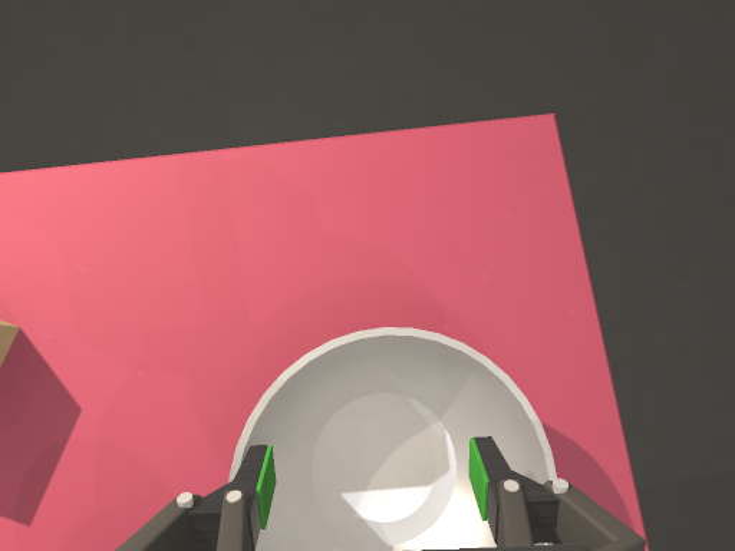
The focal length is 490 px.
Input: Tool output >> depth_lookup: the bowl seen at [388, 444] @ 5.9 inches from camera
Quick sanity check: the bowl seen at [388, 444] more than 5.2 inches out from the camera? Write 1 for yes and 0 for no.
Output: 1
